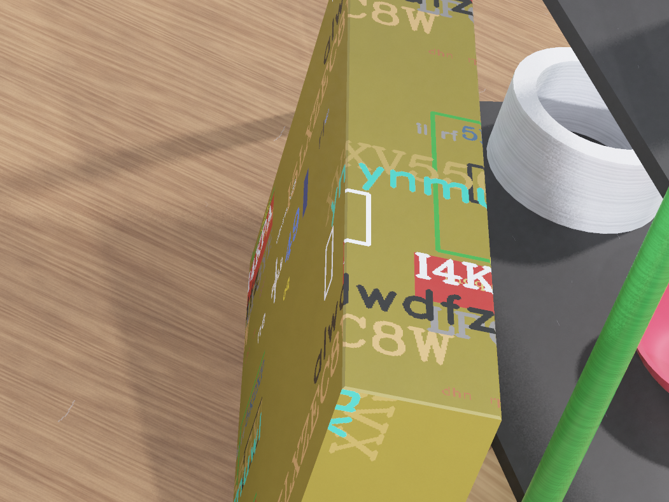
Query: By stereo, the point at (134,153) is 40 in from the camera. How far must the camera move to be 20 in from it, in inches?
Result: 20 in.
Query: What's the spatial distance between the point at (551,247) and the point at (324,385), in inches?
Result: Roughly 14.7 in.
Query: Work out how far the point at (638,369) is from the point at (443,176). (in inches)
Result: Roughly 10.7 in.
